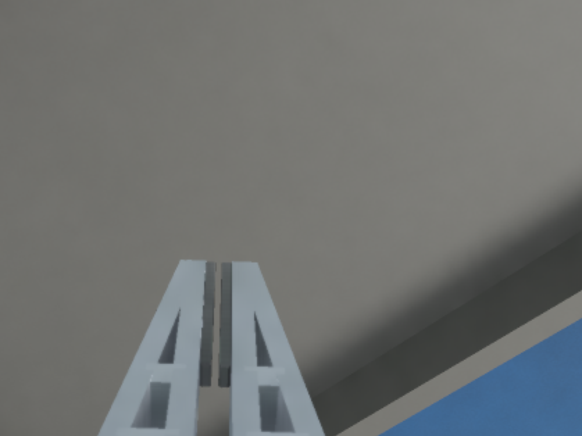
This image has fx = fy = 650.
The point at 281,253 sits 6.7 inches from the camera.
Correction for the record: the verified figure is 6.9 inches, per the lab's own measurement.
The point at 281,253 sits 6.9 inches from the camera.
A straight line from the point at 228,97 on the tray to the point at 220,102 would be 0.1 inches long.
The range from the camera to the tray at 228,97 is 6 inches.
